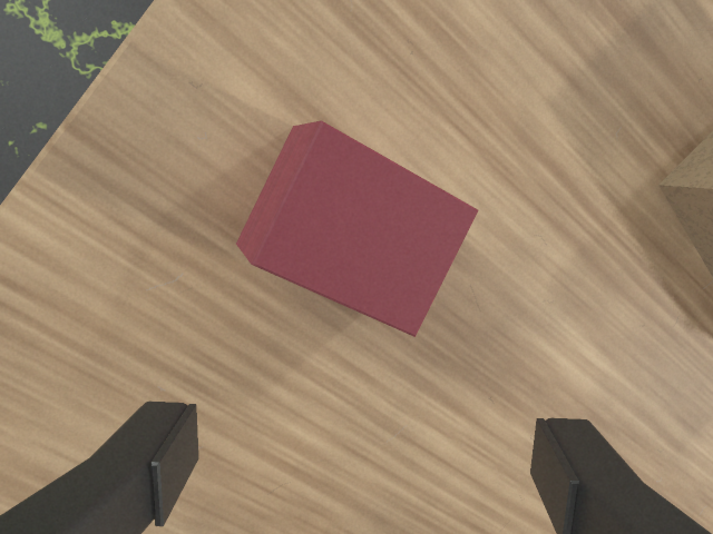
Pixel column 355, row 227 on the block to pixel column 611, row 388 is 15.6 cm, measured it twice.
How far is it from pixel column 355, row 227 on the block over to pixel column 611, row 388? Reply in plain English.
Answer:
15.6 cm
